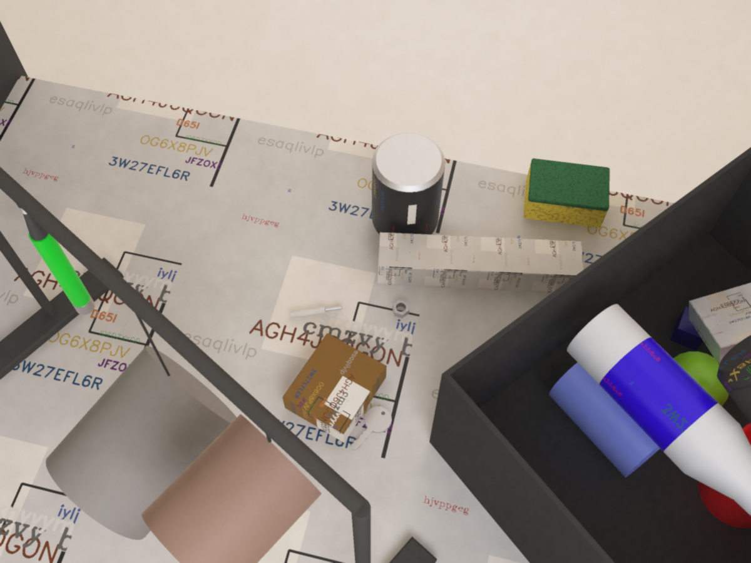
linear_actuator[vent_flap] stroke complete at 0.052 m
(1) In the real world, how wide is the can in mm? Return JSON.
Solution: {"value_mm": 72}
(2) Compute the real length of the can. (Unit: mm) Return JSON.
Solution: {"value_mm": 105}
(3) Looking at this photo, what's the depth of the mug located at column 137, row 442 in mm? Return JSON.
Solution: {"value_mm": 586}
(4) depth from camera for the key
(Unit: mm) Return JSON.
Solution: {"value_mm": 850}
